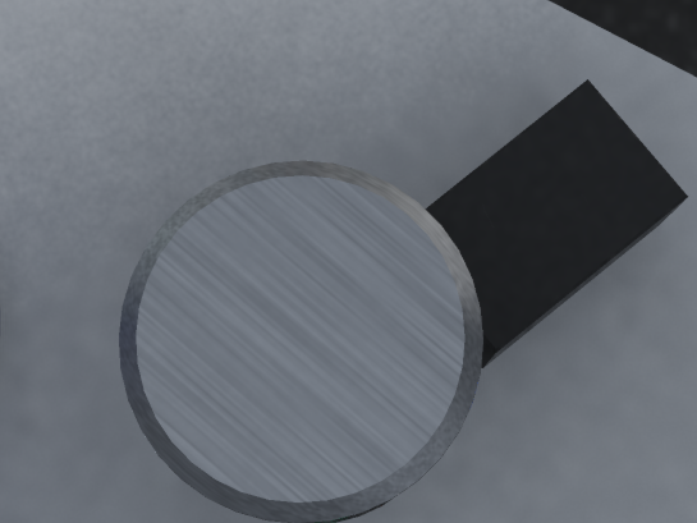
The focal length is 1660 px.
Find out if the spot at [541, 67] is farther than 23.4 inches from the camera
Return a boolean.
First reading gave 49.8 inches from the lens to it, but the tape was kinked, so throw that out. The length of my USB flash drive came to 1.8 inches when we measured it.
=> false
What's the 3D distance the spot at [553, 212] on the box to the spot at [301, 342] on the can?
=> 4 inches
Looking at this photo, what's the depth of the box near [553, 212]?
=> 16.1 inches
